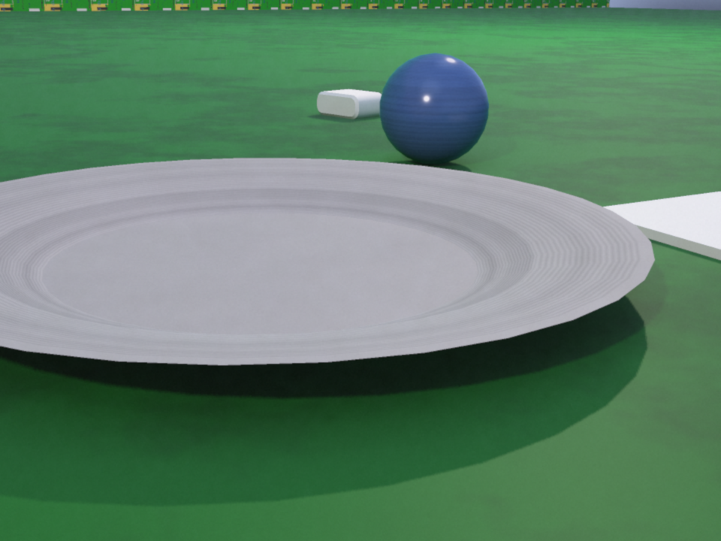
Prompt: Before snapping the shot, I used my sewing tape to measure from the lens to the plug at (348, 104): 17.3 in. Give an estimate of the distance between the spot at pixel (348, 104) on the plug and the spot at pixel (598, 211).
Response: 9.5 in

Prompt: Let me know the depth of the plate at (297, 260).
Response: 7.9 in

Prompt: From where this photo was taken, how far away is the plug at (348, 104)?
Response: 17.3 in

